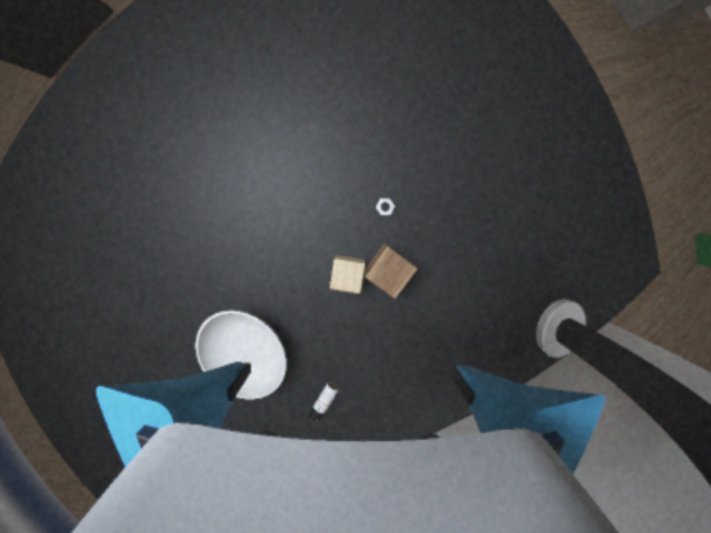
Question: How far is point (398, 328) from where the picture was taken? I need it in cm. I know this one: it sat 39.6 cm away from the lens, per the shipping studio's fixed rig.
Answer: 39.6 cm.

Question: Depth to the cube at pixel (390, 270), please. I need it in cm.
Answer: Approx. 34.1 cm.

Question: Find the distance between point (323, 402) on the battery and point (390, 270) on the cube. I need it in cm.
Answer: Approx. 21 cm.

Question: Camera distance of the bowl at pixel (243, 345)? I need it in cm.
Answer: Approx. 39.7 cm.

